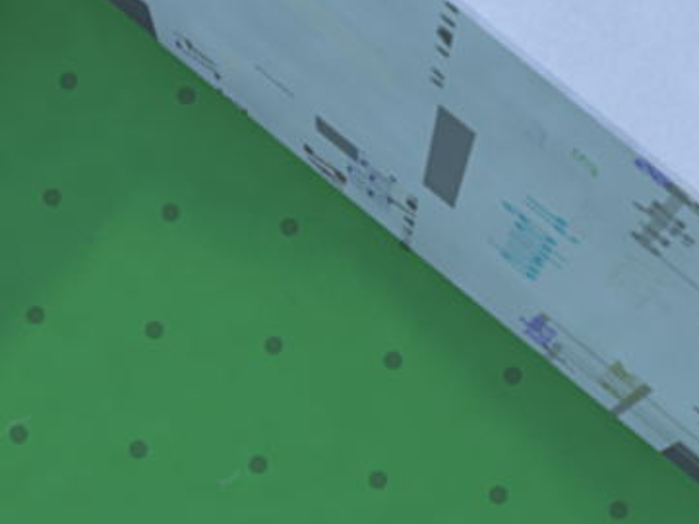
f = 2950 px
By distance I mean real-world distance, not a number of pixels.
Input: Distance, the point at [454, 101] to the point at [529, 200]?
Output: 2.8 cm
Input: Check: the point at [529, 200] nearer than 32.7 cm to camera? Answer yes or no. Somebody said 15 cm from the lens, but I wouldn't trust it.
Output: No
